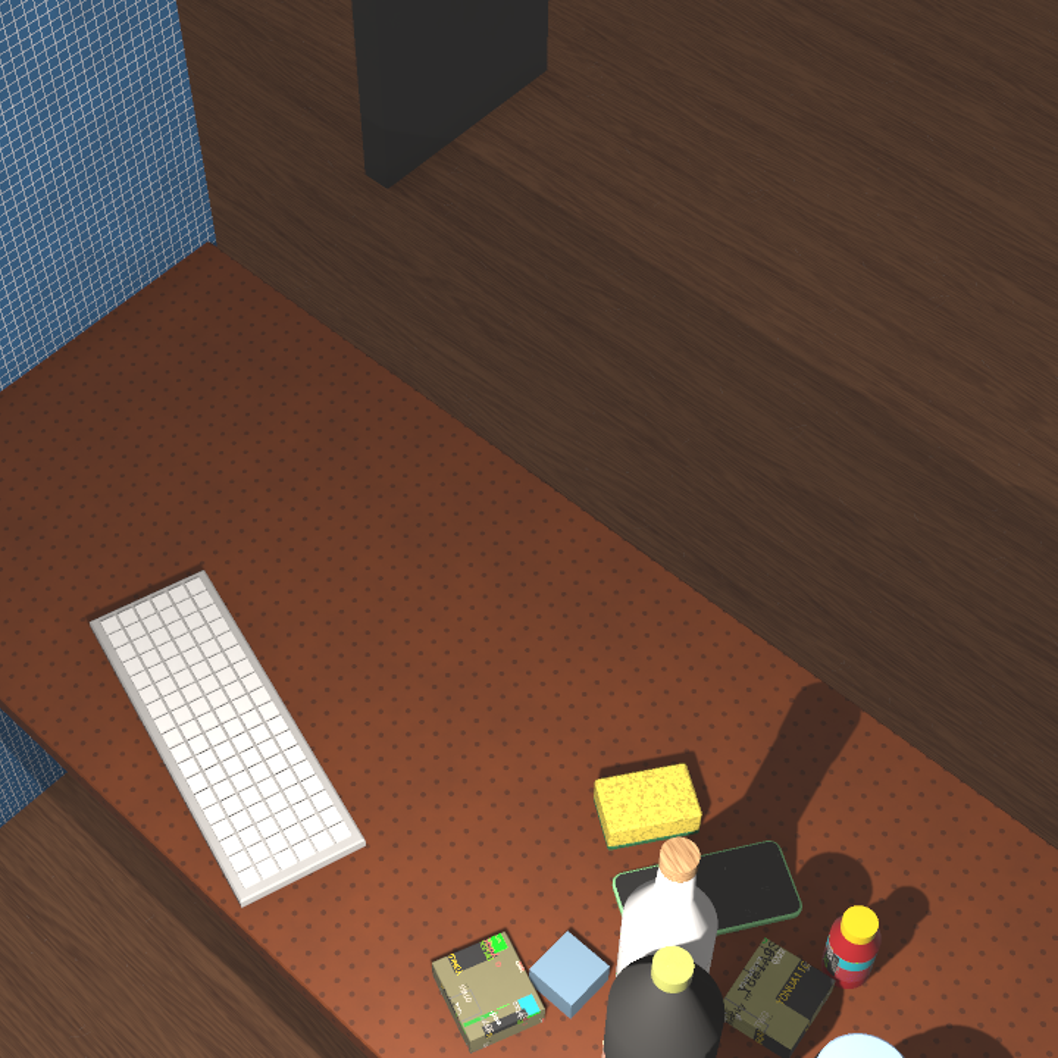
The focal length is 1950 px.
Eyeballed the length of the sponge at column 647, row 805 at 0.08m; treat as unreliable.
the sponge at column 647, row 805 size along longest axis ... 0.09m
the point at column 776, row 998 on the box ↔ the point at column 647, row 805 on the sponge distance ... 0.21m
